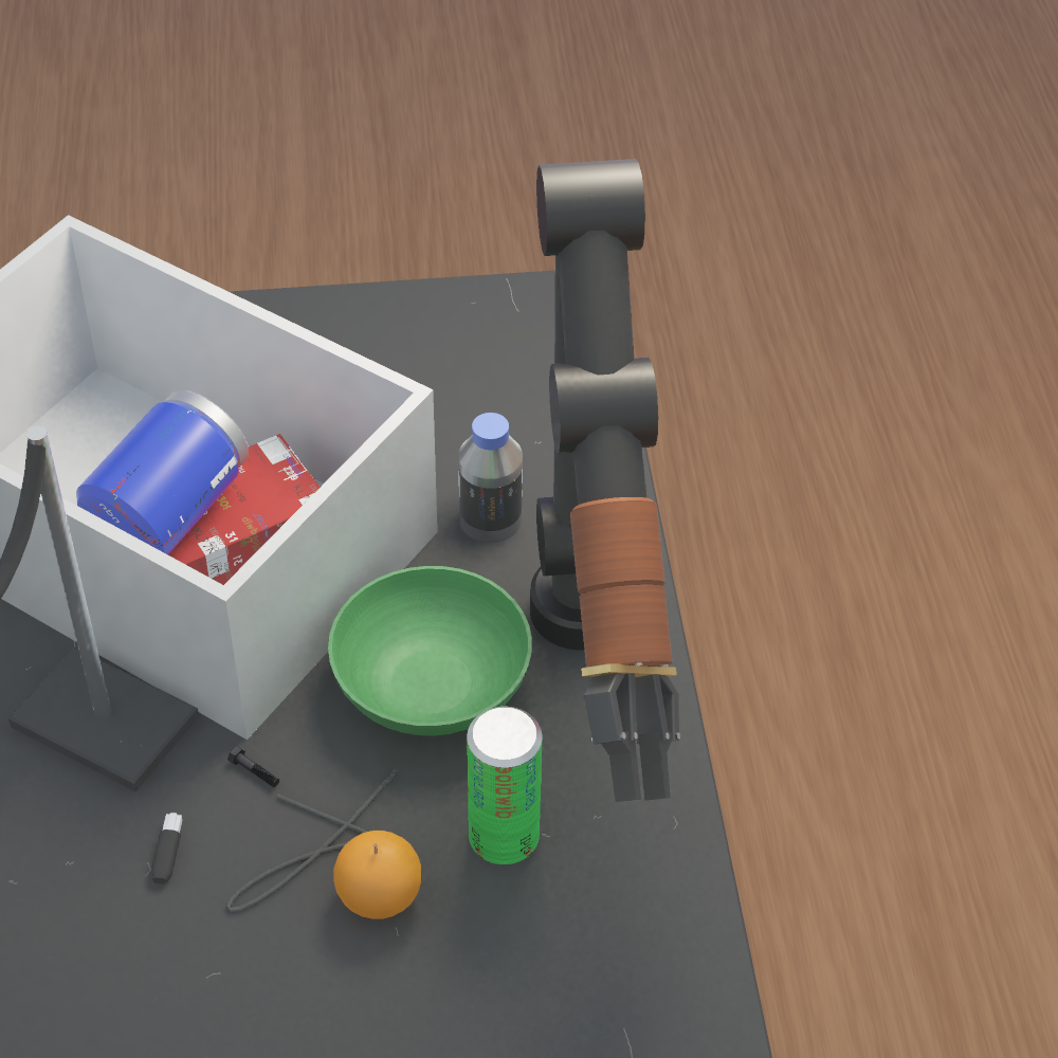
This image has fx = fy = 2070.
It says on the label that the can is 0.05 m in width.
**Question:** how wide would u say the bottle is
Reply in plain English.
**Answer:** 0.05 m

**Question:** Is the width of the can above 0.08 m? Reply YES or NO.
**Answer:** NO.

